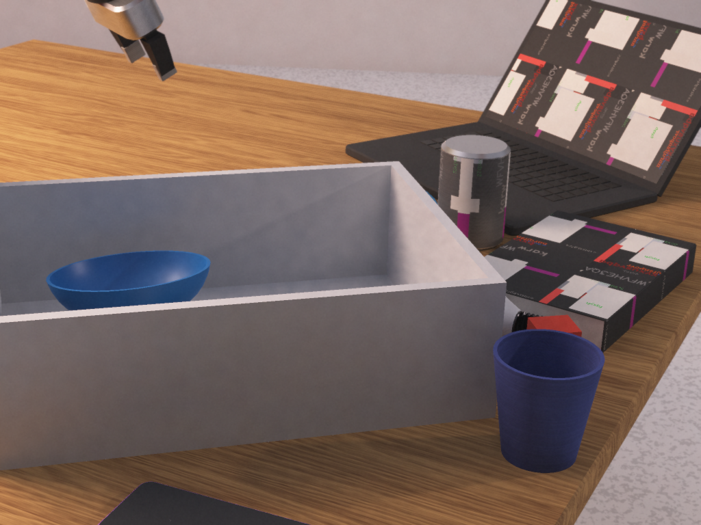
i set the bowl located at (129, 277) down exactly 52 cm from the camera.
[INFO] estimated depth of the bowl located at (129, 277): 52 cm
